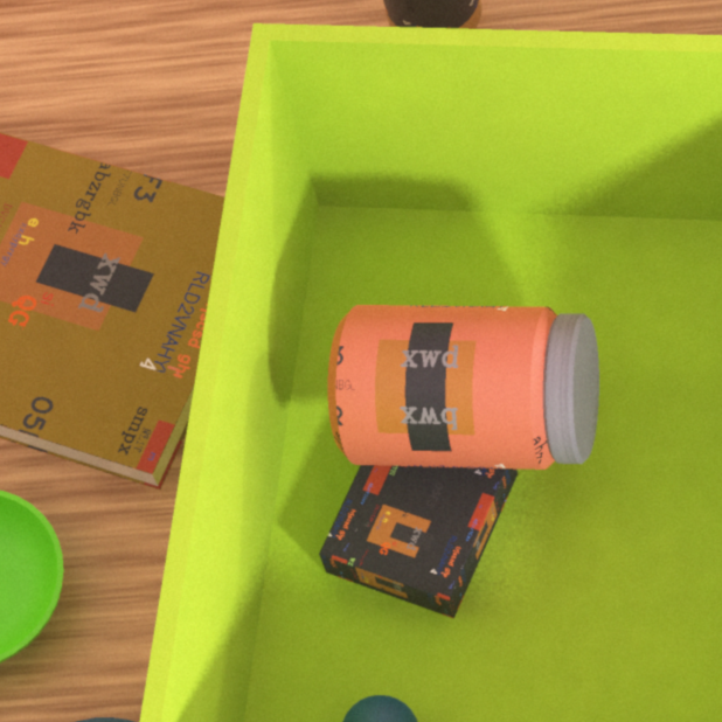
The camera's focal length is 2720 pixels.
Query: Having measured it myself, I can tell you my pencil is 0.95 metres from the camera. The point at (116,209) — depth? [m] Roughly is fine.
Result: 1.5
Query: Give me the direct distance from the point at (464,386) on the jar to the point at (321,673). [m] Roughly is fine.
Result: 0.2
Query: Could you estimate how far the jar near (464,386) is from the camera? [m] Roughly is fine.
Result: 1.3
